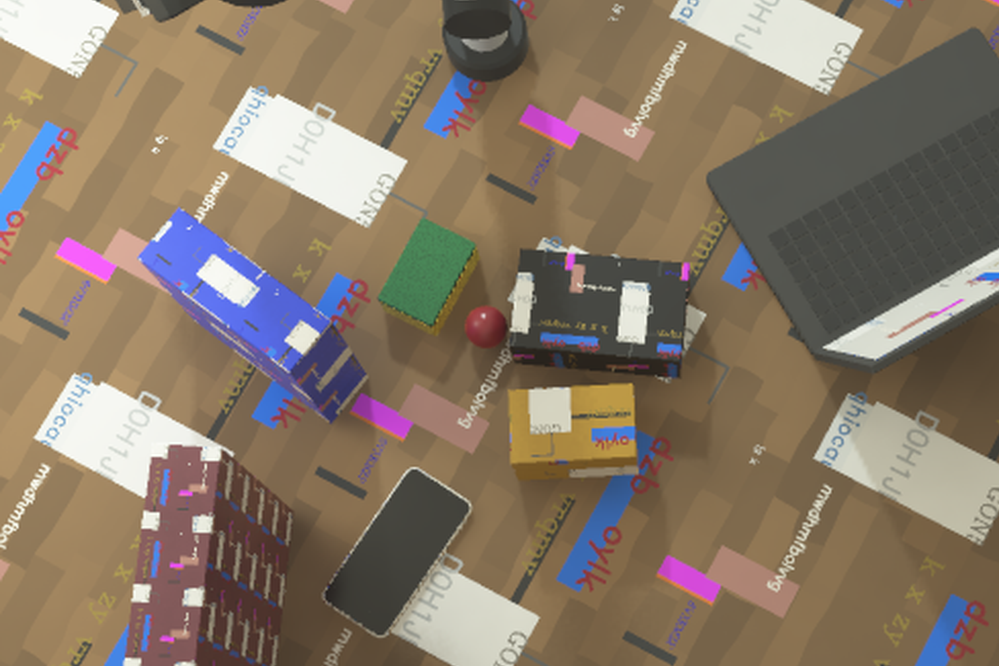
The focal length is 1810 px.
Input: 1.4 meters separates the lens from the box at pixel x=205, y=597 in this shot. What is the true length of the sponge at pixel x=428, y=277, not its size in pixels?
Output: ~0.1 meters
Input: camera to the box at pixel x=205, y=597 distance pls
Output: 1.4 meters
